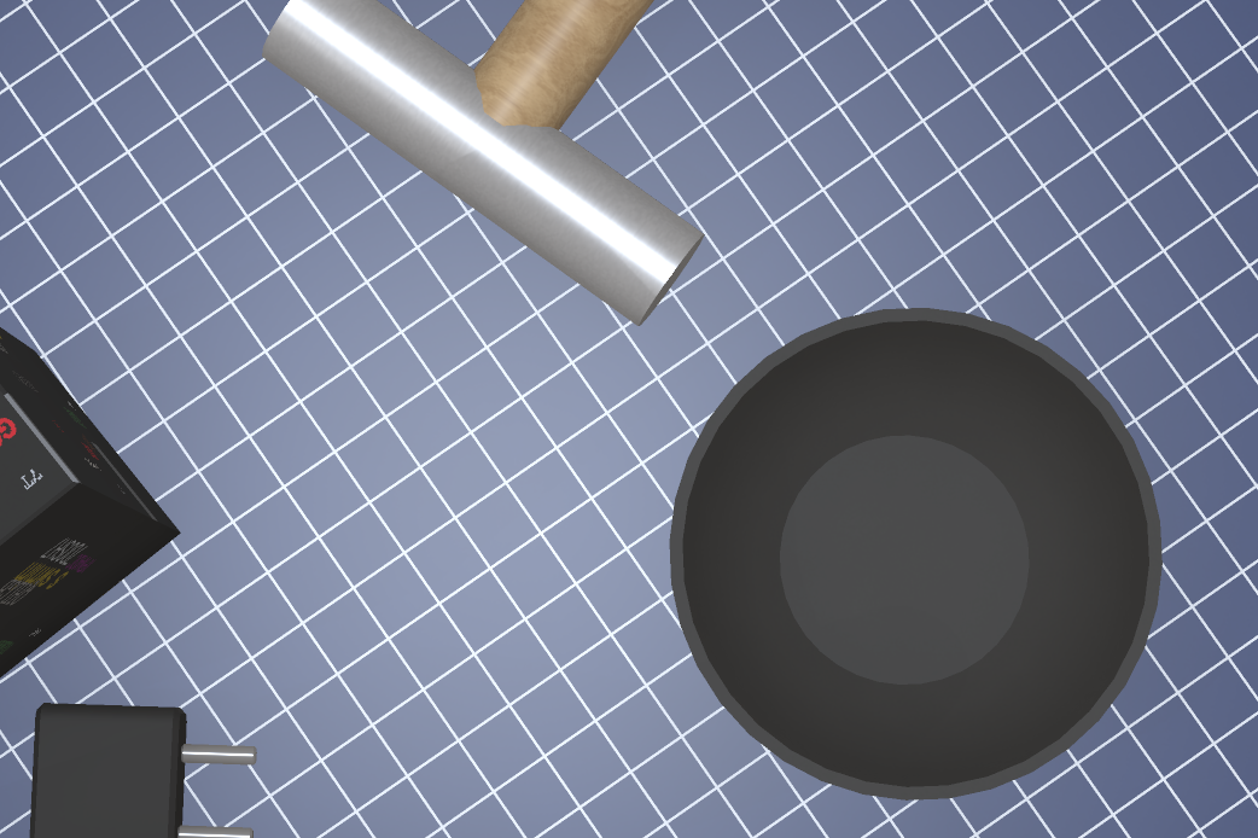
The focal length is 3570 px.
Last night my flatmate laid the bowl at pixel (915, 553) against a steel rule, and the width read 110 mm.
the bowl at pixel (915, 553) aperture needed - 110 mm
